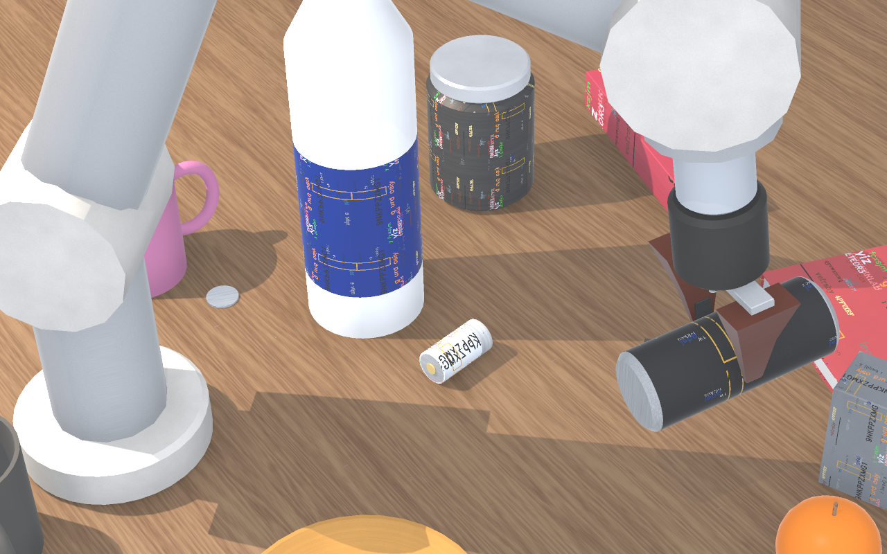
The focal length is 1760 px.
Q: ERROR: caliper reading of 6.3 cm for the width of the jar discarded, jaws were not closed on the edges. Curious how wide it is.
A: 8.3 cm
